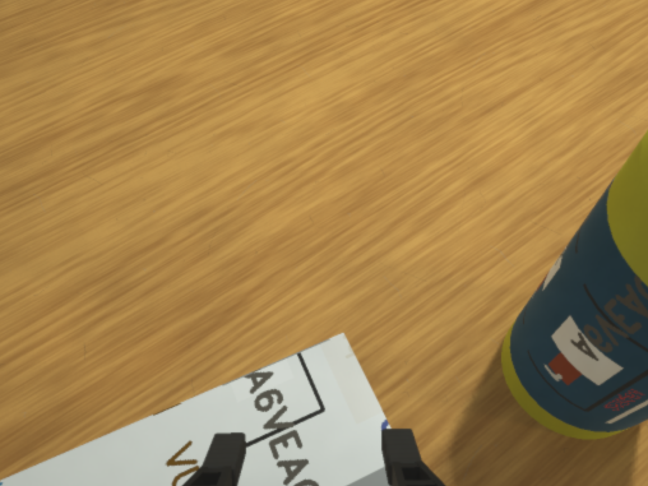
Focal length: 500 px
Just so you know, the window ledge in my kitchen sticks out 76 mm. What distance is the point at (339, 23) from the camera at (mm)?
About 375 mm.
